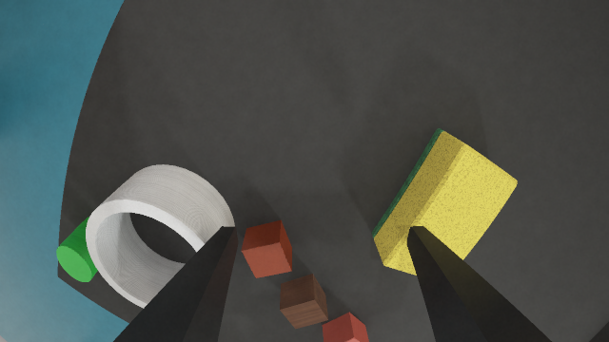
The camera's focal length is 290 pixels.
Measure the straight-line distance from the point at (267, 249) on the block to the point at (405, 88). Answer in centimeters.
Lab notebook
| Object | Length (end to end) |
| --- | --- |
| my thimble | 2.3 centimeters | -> 12.6
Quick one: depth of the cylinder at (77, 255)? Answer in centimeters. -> 15
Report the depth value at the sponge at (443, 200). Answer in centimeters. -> 14.5
